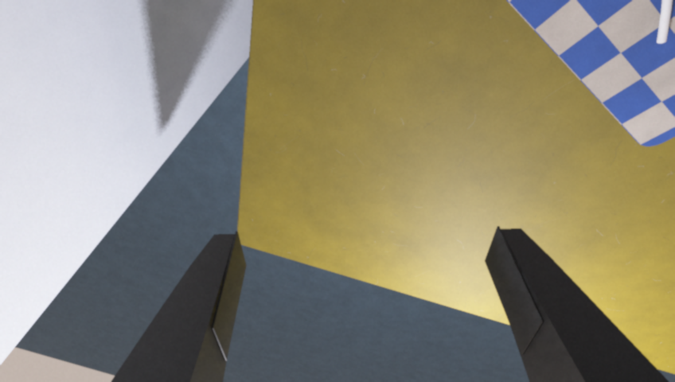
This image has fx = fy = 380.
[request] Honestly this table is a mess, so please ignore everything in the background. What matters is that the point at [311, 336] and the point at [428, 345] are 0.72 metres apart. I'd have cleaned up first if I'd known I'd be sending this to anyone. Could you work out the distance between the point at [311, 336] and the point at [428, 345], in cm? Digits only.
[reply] 72
